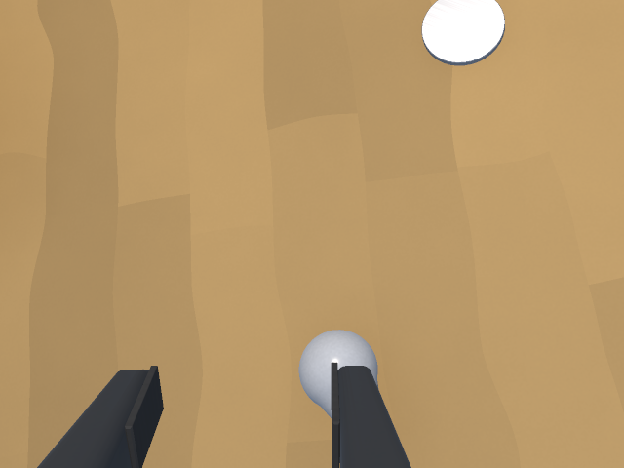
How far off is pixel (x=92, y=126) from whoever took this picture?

215 mm

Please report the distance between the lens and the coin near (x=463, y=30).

180 mm

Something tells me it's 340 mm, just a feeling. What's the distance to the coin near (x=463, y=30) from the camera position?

180 mm

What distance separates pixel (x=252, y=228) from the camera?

187 mm

